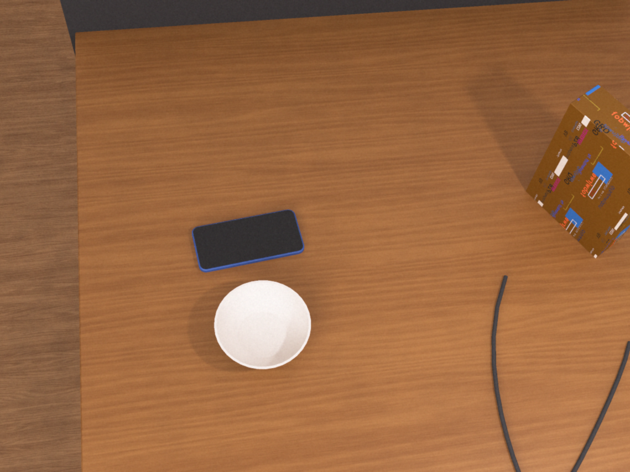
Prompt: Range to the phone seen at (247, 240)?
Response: It's 124.3 cm away.

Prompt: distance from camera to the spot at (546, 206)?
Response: Maybe 130.4 cm.

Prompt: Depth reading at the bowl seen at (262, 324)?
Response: It's about 118.1 cm away.

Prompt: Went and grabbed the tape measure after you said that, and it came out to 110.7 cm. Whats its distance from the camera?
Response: 110.7 cm from the camera.

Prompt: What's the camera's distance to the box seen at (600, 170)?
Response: The depth is 108.6 cm.

